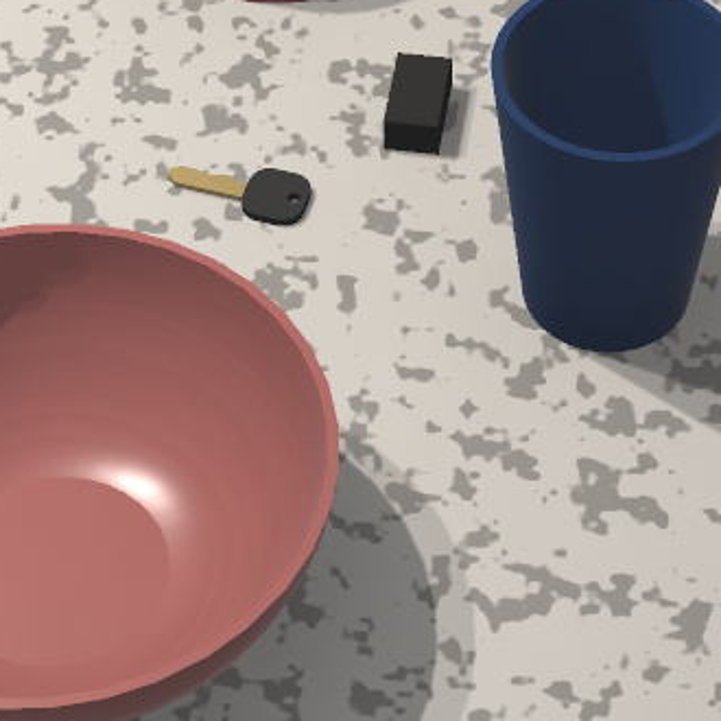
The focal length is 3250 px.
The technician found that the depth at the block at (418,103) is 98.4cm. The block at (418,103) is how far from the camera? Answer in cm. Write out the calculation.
Distance from the camera ≈ 98.4 cm, as given
Answer: 98.4 cm
